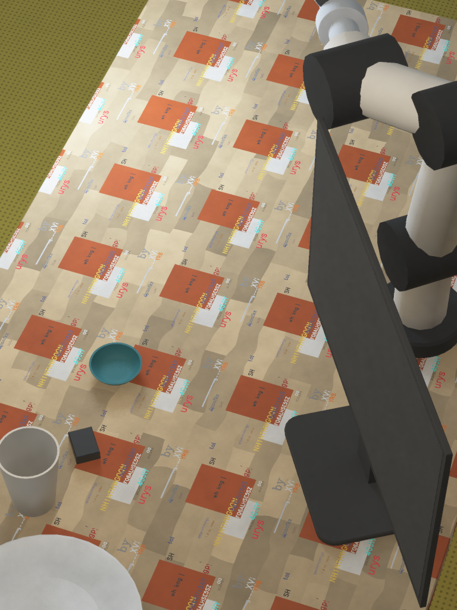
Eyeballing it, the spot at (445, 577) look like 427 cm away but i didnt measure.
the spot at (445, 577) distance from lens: 330 cm
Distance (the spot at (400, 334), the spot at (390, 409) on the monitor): 15 cm
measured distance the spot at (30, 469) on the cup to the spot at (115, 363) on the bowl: 23 cm
